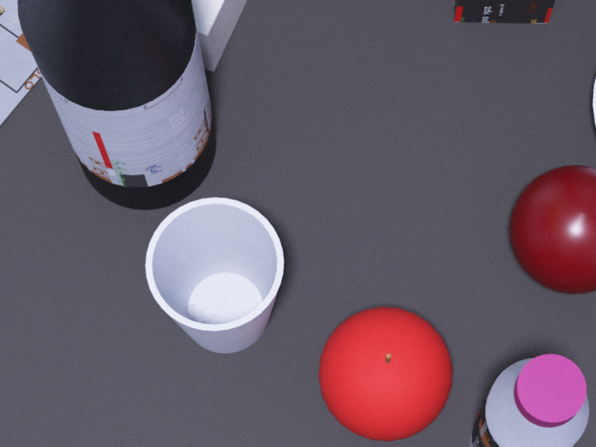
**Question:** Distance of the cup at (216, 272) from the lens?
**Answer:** approx. 87.2 centimeters

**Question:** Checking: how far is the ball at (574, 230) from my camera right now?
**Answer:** approx. 81.5 centimeters

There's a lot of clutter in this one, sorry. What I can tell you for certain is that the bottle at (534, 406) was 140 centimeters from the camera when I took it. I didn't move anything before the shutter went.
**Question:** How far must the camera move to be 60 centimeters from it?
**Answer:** 80 centimeters

